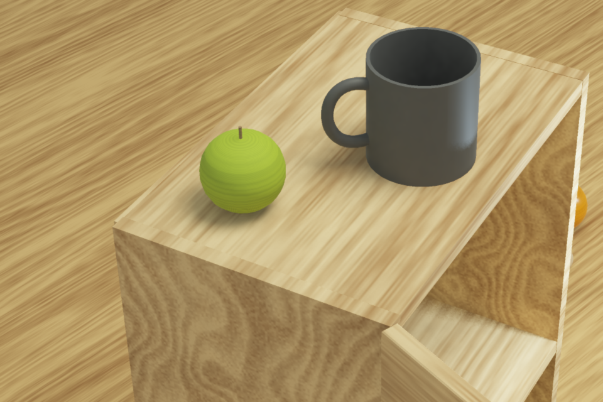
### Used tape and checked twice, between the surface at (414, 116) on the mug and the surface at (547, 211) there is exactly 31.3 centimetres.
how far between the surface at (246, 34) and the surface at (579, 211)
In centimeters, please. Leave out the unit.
76.7

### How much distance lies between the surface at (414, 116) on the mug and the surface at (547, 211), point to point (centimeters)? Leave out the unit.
31.3

